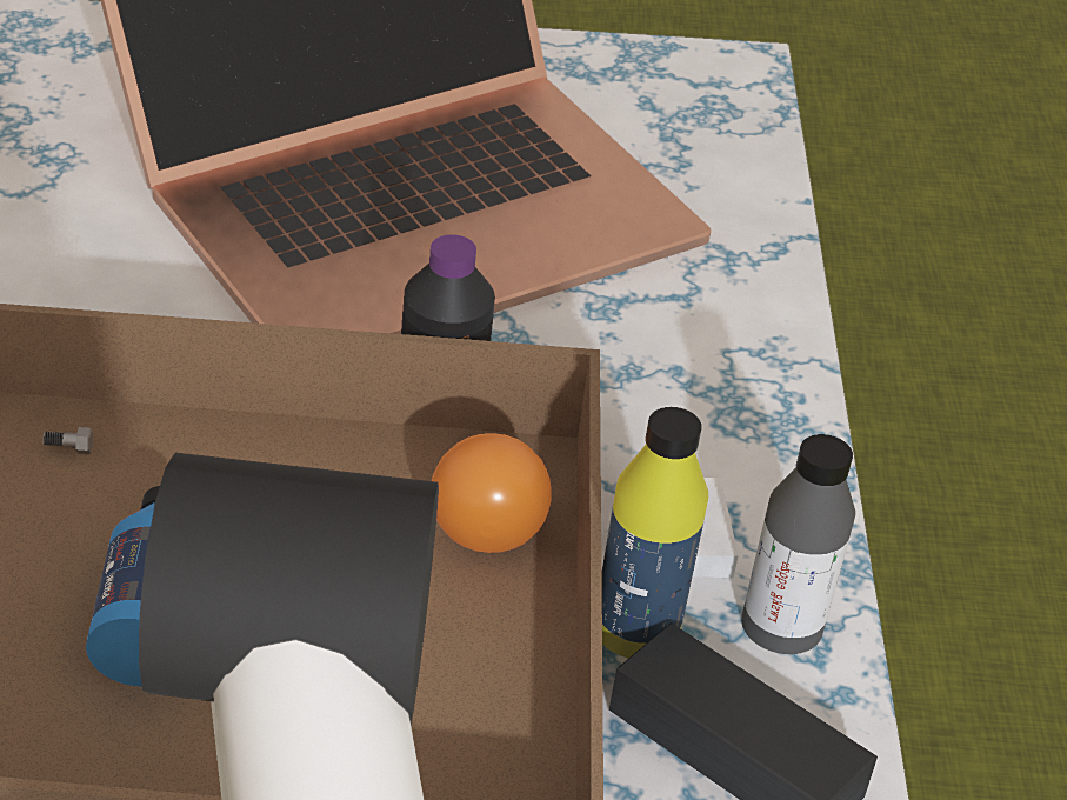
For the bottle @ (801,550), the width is 0.05 m.
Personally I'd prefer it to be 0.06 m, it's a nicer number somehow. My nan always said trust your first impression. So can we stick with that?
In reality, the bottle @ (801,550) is 0.05 m wide.
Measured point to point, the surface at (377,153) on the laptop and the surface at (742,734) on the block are 0.64 m apart.
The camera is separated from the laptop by 1.65 m.
